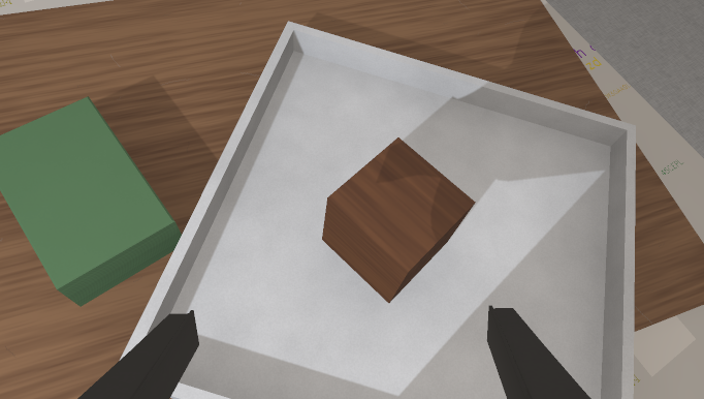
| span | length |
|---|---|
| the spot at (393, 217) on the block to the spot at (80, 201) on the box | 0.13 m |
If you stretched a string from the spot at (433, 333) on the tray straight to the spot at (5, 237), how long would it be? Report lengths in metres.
roughly 0.2 m
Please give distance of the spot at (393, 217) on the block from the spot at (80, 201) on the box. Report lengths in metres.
0.13 m
